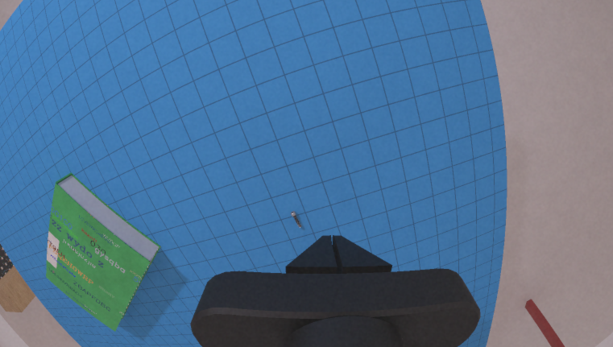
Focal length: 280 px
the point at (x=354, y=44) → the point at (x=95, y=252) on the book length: 33.9 cm
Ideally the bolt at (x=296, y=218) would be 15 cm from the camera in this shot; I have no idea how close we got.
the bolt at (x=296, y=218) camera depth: 25.4 cm
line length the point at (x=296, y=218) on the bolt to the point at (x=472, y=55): 21.7 cm
